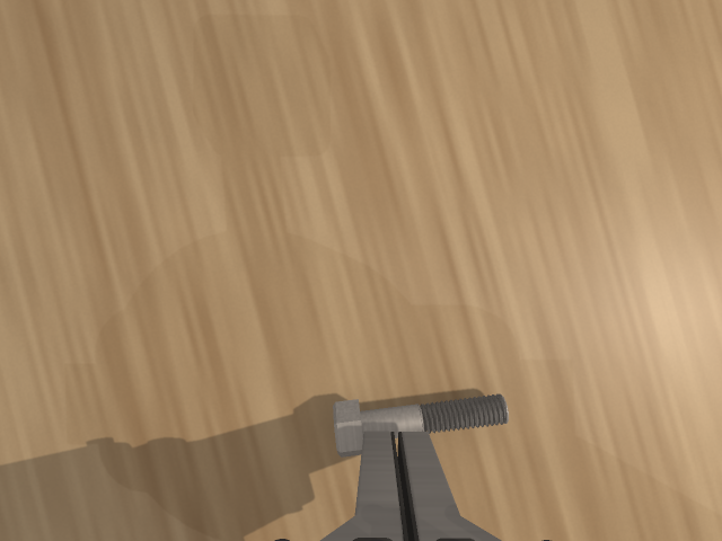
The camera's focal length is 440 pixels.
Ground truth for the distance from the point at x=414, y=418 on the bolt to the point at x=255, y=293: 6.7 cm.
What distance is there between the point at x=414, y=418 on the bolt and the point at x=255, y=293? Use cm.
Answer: The distance from the point at x=414, y=418 on the bolt to the point at x=255, y=293 is 6.7 cm.
